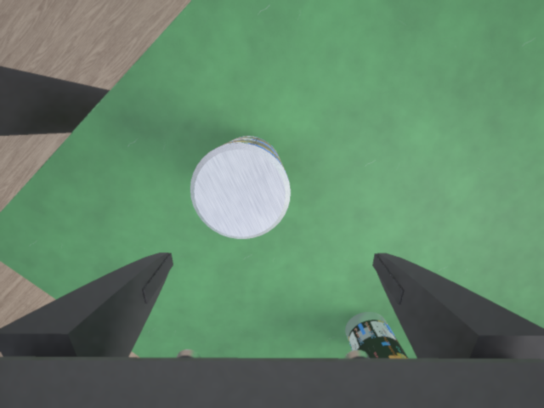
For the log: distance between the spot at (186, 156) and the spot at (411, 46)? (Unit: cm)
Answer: 26.5
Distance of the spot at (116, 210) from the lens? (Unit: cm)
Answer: 28.6
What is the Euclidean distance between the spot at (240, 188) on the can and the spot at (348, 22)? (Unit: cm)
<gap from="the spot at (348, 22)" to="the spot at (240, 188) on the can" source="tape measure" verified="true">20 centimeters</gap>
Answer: 20
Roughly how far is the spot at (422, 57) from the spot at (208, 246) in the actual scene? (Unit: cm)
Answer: 31.7
